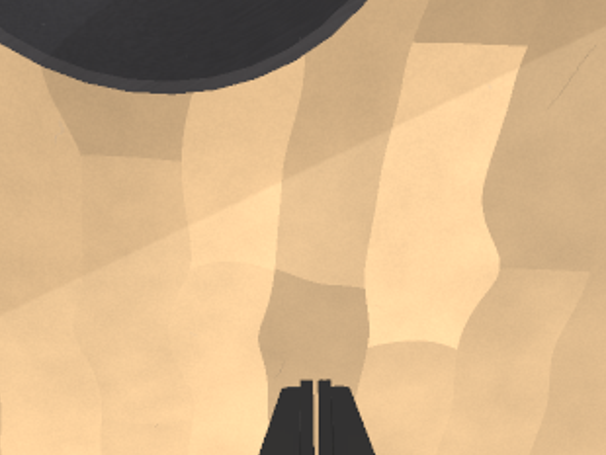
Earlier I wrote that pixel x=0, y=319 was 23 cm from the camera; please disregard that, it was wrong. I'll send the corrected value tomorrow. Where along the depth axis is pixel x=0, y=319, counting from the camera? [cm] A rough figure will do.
25 cm
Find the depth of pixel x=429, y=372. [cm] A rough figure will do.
27 cm
